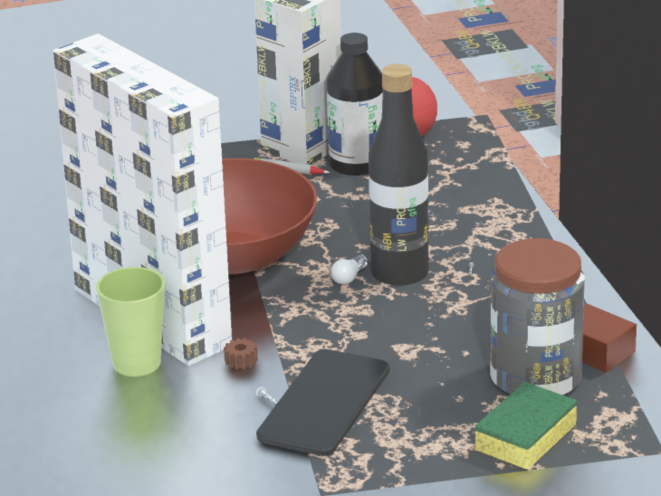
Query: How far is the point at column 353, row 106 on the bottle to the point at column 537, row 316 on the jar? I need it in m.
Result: I'd say 0.49 m.
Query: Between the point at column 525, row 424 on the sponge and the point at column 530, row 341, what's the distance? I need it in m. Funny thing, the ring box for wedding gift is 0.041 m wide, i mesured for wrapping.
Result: They're about 0.09 m apart.
